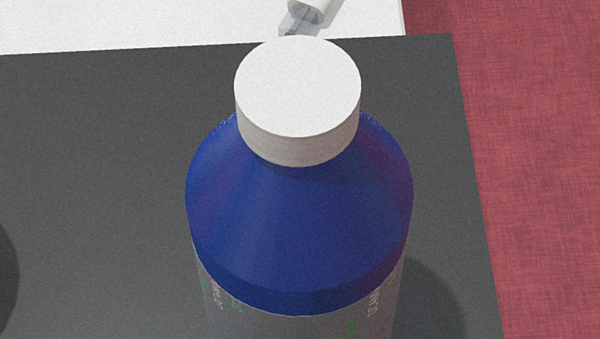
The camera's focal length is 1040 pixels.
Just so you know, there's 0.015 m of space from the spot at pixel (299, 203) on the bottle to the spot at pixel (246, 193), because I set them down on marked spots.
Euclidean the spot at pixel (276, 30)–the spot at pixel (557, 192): 0.772 m
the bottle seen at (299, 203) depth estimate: 0.275 m
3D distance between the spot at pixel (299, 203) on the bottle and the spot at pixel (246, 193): 0.015 m
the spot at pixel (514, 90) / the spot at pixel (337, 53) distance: 1.035 m
